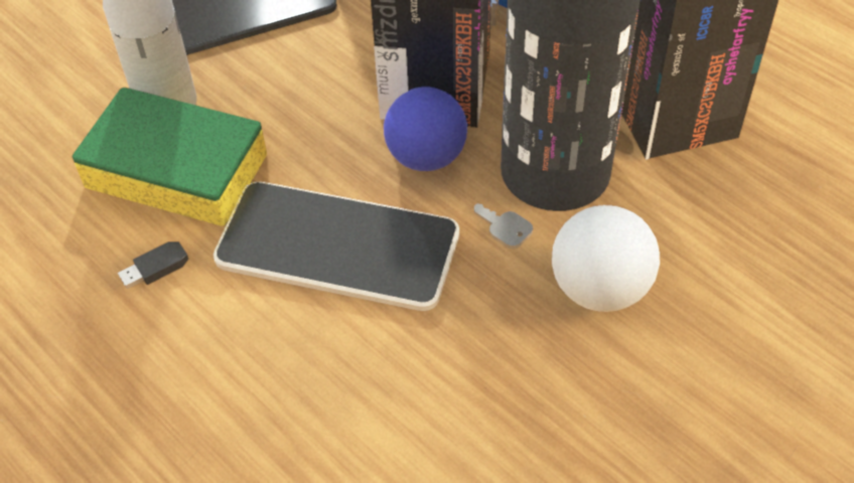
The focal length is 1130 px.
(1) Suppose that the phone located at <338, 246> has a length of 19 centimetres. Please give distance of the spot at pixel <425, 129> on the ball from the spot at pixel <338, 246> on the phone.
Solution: 12 centimetres
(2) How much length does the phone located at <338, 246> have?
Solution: 19 centimetres
